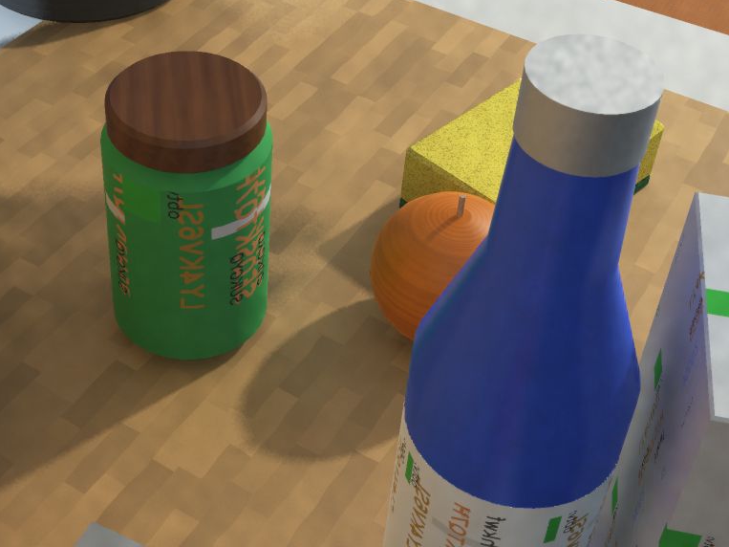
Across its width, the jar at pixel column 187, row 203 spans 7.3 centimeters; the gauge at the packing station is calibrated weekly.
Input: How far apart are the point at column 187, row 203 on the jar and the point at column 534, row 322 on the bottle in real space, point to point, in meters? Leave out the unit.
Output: 0.212
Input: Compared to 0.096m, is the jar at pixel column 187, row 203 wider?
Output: No
